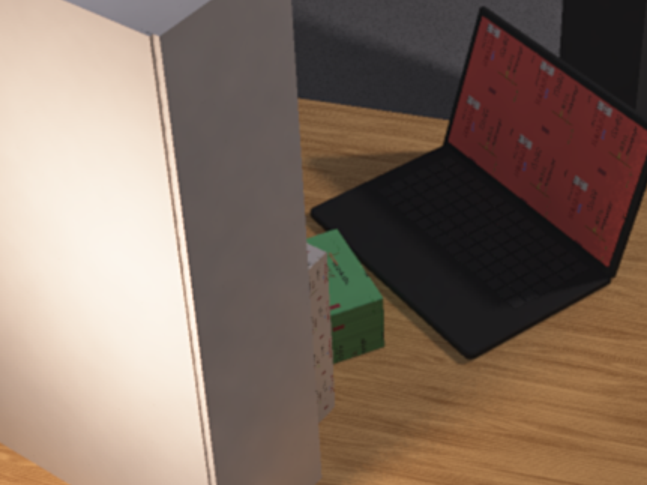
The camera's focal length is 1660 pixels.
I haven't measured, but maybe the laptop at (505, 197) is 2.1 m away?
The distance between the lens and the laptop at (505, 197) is 2.02 m.
